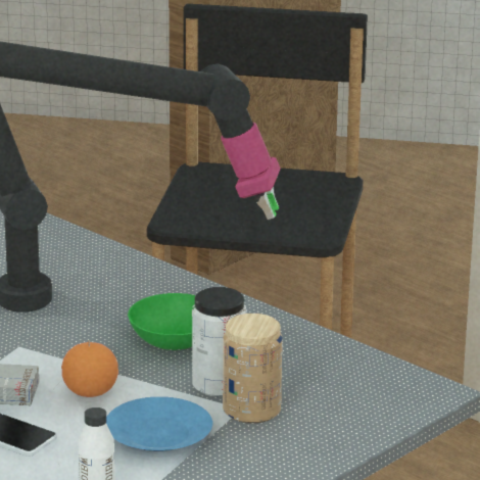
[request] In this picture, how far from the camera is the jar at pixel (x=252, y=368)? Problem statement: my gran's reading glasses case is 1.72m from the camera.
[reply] Along the camera's viewing axis, the jar at pixel (x=252, y=368) is 3.06m out.
